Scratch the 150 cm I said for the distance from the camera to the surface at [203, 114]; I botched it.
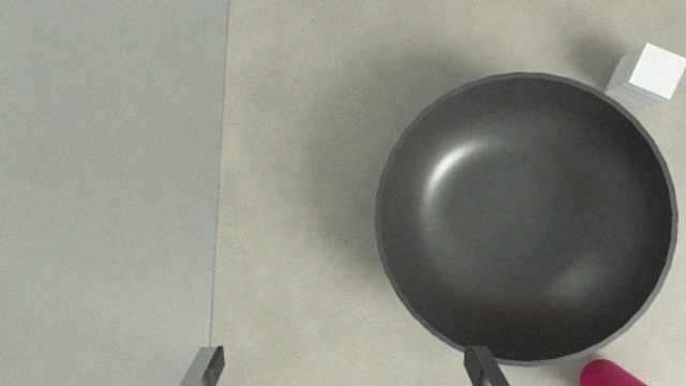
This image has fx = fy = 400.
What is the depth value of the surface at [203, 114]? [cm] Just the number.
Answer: 112
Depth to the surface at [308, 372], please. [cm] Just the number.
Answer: 26
